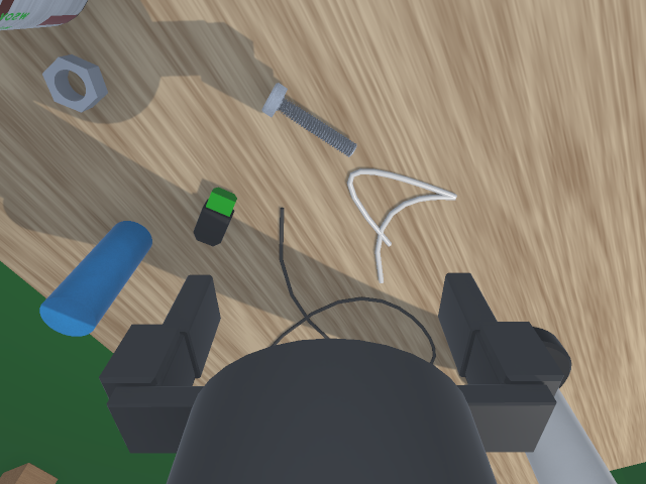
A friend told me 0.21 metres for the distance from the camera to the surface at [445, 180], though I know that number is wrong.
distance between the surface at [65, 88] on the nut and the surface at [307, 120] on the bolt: 0.143 metres.
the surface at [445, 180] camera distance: 0.263 metres.
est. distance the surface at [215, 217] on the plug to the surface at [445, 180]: 0.159 metres.
